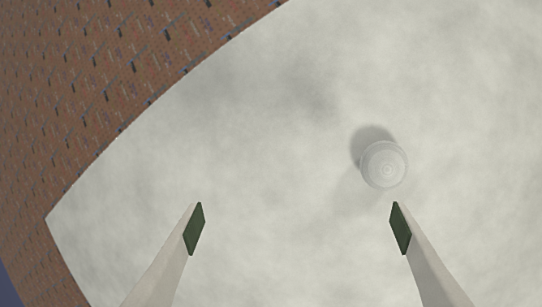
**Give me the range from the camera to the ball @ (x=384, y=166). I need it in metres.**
Roughly 0.206 m

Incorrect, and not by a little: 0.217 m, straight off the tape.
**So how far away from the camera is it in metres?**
0.217 m

